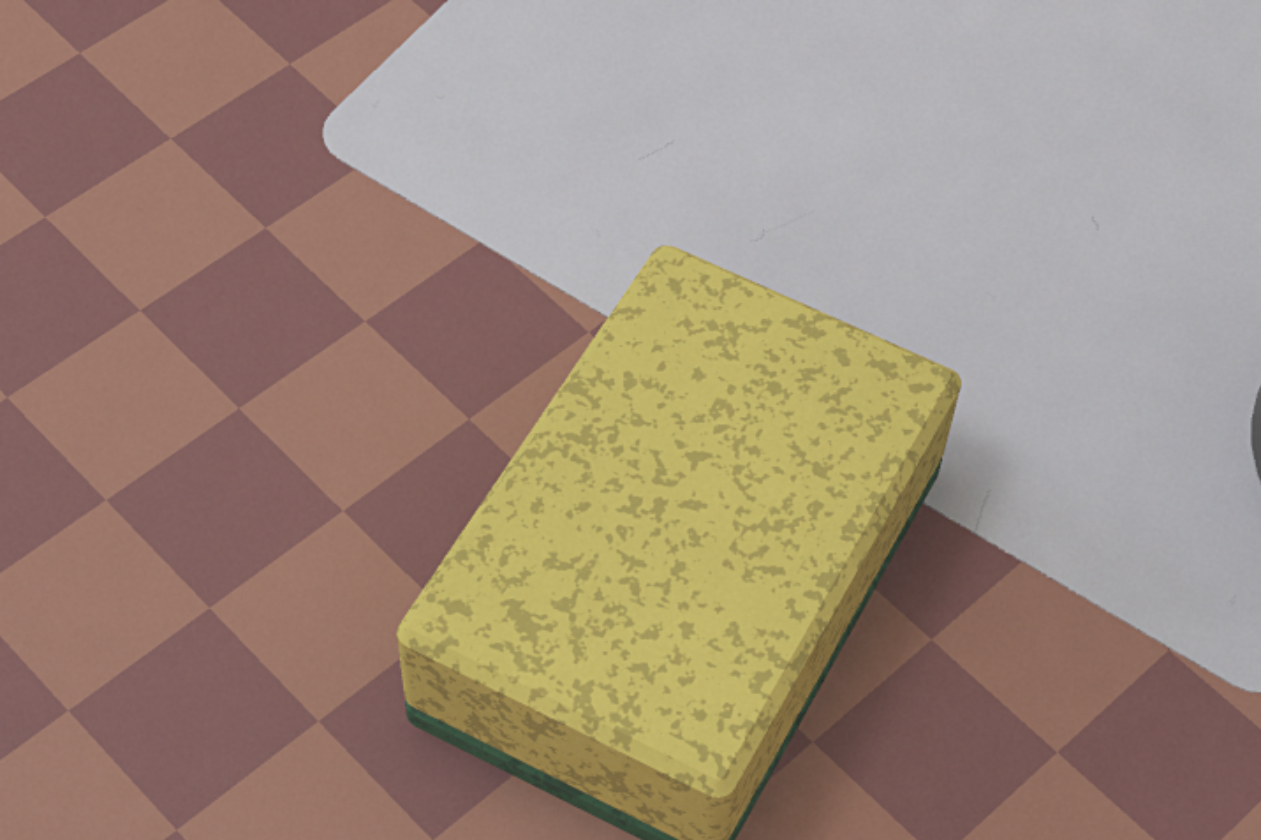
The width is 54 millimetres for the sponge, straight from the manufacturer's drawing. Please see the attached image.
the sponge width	54 millimetres
